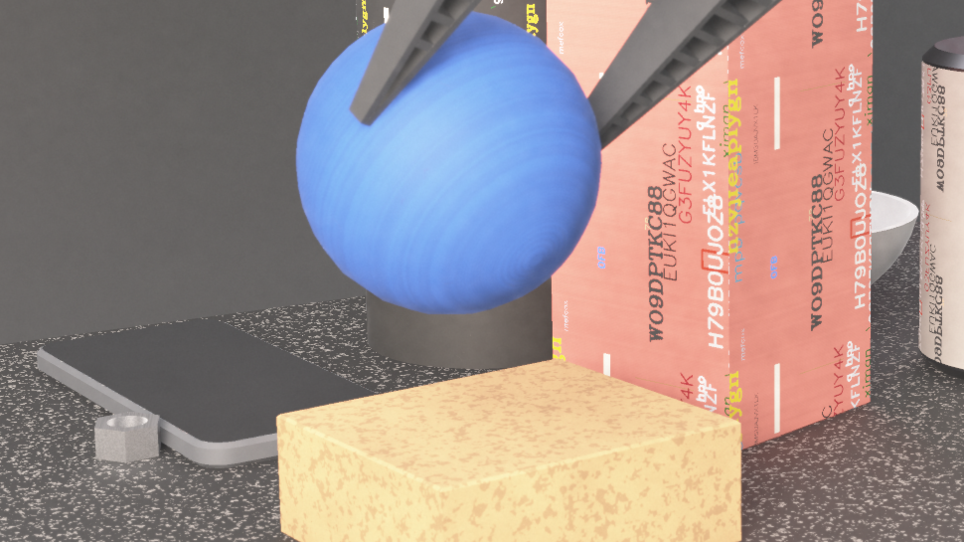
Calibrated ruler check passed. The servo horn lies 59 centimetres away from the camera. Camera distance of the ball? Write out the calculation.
Physical span ≈ 6.5 cm
Edge pixels: (298, 186), (600, 145)
Span in the image = √((600 - 298)² + (186 - 145)²) = 305 px
Focal length ≈ 2410 px
Depth = focal length · physical span / span in the image = 2410 · 6.5 / 305 = 51.4 cm
